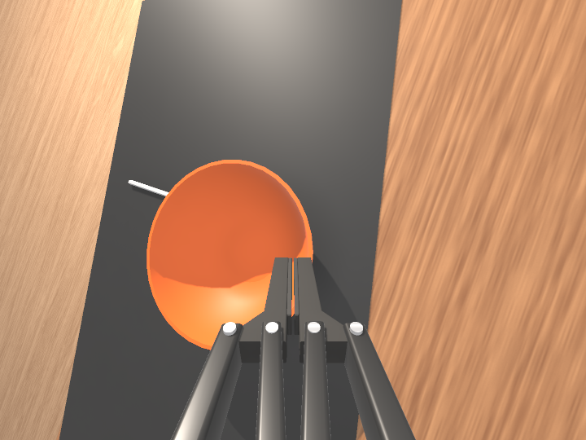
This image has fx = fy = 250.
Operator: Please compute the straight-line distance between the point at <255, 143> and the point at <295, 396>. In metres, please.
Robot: roughly 0.243 m
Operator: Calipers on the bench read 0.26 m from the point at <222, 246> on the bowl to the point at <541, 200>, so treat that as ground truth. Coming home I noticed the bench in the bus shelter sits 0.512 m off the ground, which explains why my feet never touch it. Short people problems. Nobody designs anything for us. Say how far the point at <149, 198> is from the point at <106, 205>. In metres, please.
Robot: roughly 0.068 m
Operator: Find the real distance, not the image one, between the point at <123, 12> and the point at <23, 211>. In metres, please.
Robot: roughly 1.512 m
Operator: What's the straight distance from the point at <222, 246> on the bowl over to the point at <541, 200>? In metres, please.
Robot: 0.26 m
